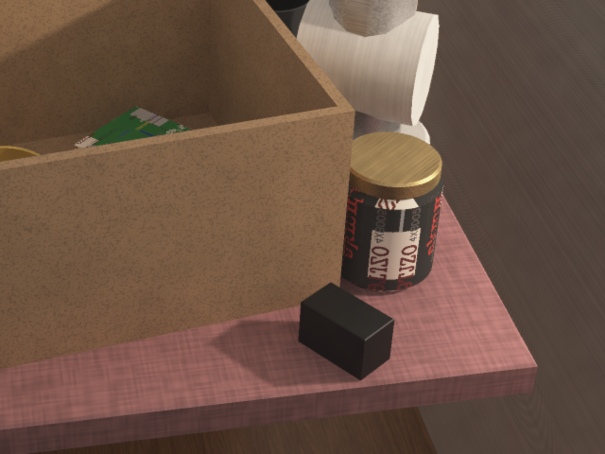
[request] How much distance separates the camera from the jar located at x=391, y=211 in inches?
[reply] approximately 38.4 inches
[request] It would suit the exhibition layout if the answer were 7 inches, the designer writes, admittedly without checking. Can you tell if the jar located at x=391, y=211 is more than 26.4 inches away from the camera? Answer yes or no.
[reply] yes
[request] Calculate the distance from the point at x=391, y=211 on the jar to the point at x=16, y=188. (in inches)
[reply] approximately 11.2 inches
